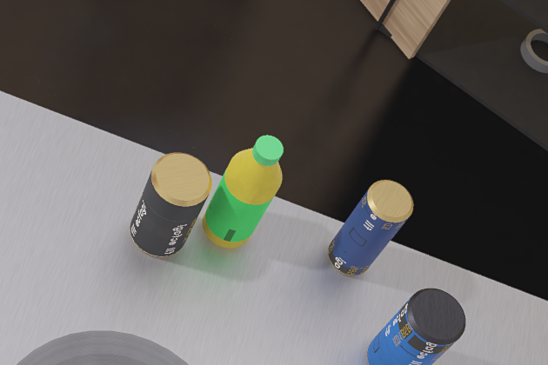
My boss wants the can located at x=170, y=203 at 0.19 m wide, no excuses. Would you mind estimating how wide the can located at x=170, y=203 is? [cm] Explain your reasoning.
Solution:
Distance from the camera ≈ 133.0 cm
Edge pixels: (143, 191), (197, 217)
Size in pixels = √((197 − 143)² + (217 − 191)²) = 60 px
Focal length ≈ 1250 px
Actual size = distance from the camera × size in pixels ÷ focal length = 133.0 × 60 ÷ 1250 = 6.4 cm
